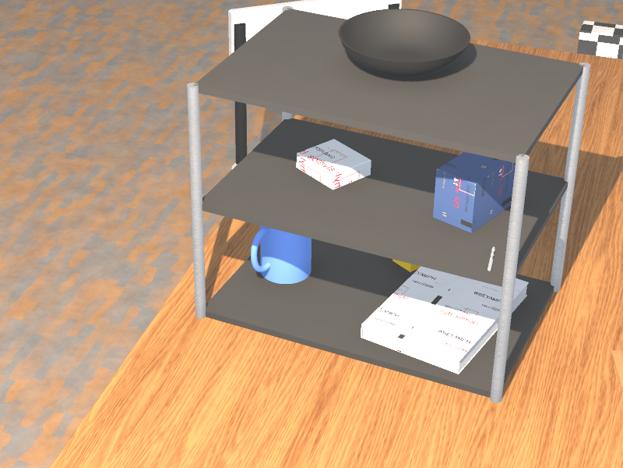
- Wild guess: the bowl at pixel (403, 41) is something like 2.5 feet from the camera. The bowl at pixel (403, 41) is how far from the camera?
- Looks like 6.4 feet.
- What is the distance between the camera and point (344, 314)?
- I'd estimate 6.6 feet.
